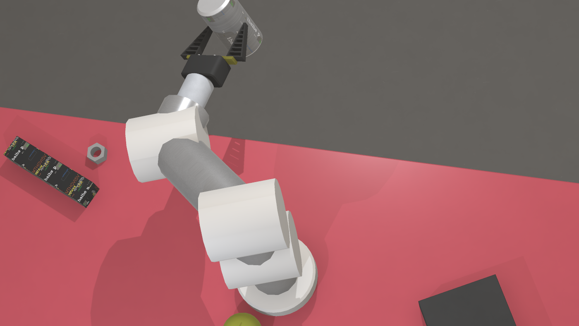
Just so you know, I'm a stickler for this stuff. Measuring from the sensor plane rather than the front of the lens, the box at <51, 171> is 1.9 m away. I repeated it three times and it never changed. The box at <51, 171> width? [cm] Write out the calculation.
Depth ≈ 190.0 cm, as given
Endpoints: (44, 182), (58, 161)
Size in the image = √((58 − 44)² + (182 − 161)²) = 25 px
Focal length ≈ 1060 px
Physical size = depth × size in the image ÷ focal length = 190.0 × 25 ÷ 1060 = 4.5 cm
